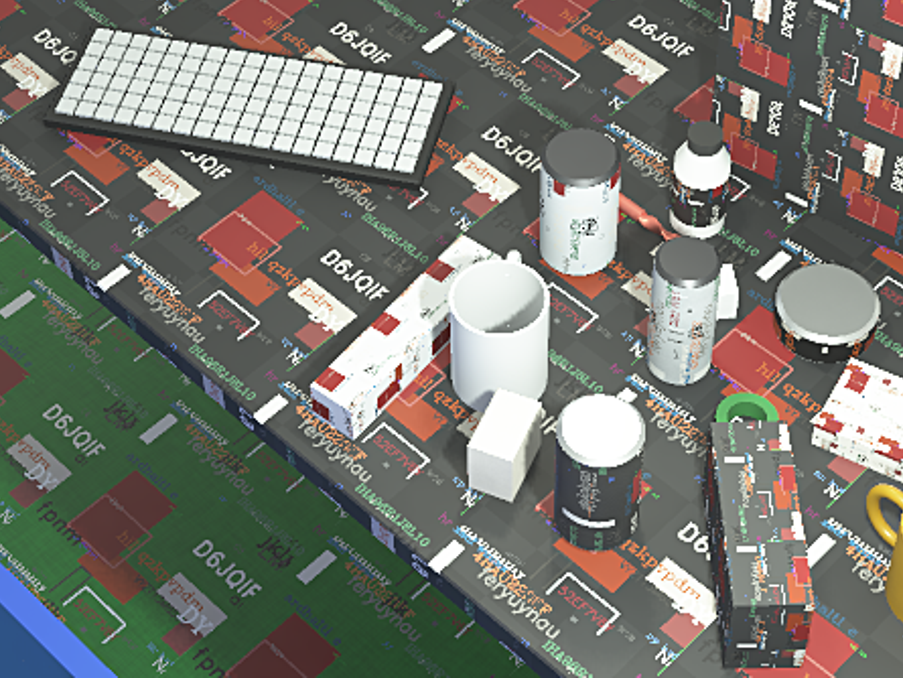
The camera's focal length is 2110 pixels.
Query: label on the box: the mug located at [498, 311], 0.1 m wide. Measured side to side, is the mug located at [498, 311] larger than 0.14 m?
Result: no
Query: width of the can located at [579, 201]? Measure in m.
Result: 0.09 m
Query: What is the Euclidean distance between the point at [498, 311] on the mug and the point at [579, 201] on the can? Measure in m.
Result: Straight line: 0.15 m.
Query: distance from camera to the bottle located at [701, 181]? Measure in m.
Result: The depth is 2.38 m.
